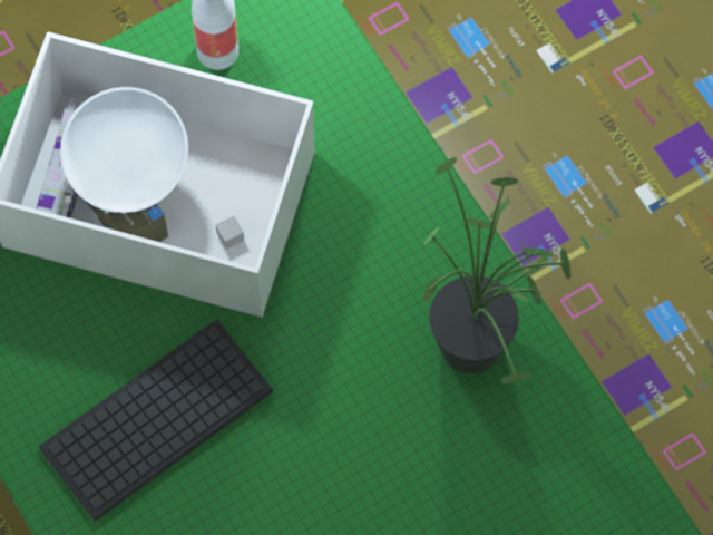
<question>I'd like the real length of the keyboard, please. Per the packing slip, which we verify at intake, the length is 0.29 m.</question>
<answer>0.29 m end to end.</answer>
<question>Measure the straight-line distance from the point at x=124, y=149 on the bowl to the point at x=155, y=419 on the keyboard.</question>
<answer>I get 0.36 m.</answer>
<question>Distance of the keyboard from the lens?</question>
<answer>That's 3.29 m.</answer>
